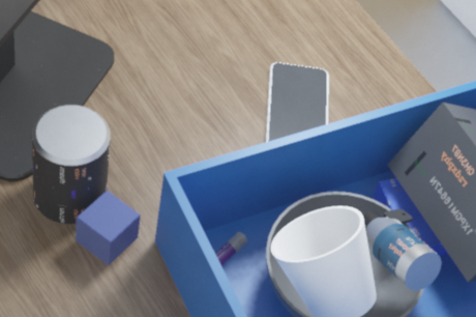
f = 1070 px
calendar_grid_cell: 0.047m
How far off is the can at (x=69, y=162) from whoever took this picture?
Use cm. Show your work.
True size ≈ 7.2 cm
Edges: (32, 164), (108, 164)
Size in the image = 108 − 32 = 76 px
Distance = focal length × true size / size in the image = 1070 × 7.2 / 76 = 101.4 cm
